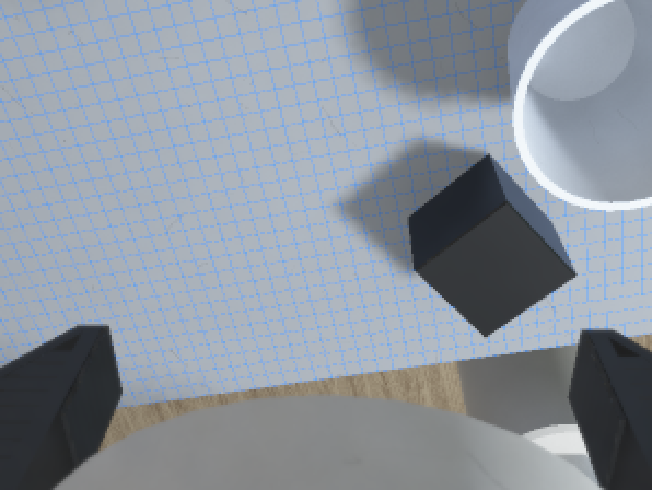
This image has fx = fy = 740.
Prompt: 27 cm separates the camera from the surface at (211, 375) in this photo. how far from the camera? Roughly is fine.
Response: It's 27 cm, as stated.

